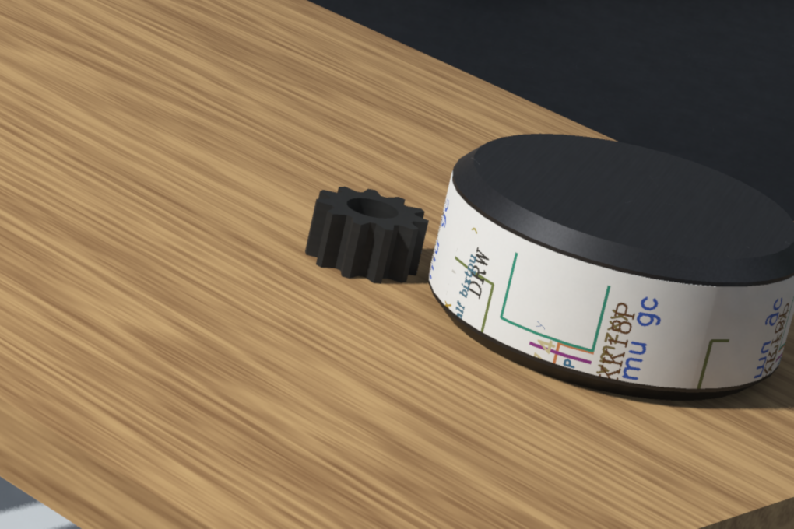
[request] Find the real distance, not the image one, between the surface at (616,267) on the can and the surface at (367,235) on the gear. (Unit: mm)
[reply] approx. 73 mm
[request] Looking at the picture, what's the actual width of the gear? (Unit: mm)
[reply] approx. 27 mm
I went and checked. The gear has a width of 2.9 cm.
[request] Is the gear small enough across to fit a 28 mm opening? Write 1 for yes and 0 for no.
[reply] 0
